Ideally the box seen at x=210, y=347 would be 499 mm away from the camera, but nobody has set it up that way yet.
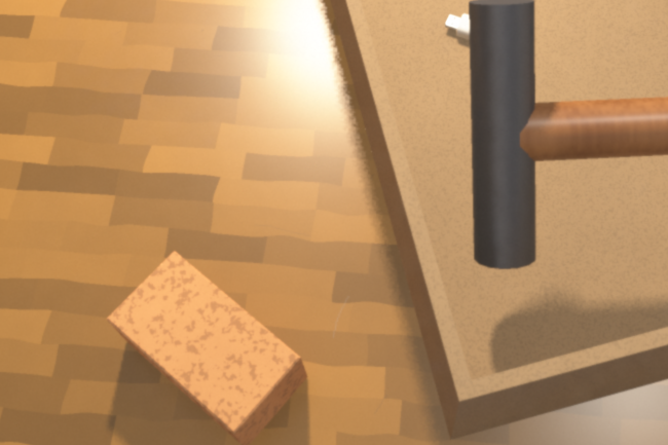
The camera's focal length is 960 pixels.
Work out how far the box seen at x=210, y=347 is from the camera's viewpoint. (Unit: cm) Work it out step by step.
True size ≈ 4.0 cm
Opposite edges: (175, 384), (243, 309)
Size in pixels = √((243 − 175)² + (384 − 309)²) = 101 px
Depth = focal length × true size ÷ size in pixels = 960 × 4.0 ÷ 101 = 38.0 cm
